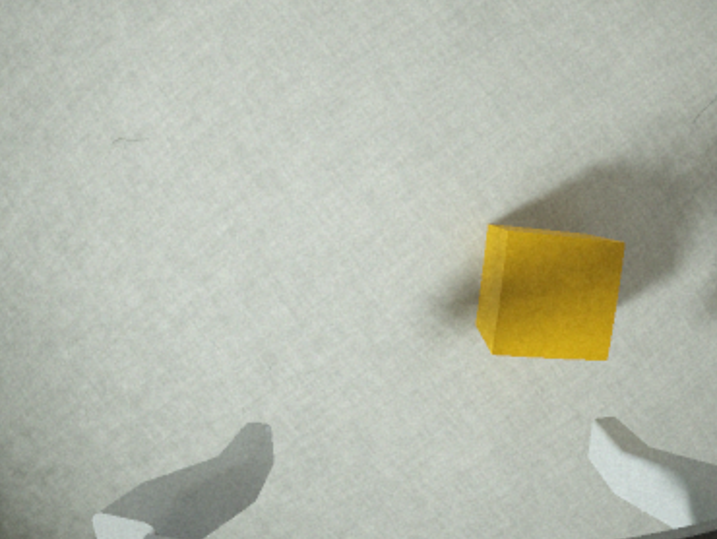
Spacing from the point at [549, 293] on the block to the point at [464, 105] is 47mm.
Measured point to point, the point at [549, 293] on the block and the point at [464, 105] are 47mm apart.
